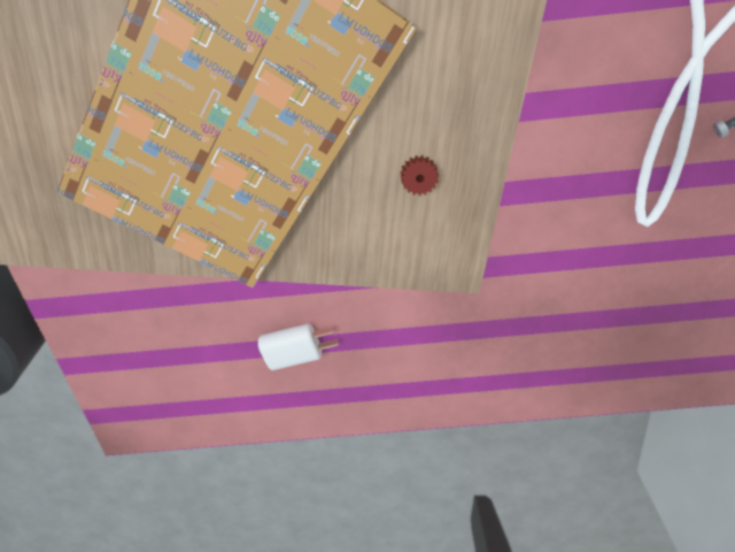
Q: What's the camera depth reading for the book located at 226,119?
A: 349 mm
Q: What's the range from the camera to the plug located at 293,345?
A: 444 mm
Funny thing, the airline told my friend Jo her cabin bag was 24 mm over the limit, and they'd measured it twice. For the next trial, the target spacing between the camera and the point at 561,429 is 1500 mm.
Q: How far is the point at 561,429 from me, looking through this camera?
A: 1501 mm
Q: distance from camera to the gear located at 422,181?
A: 381 mm
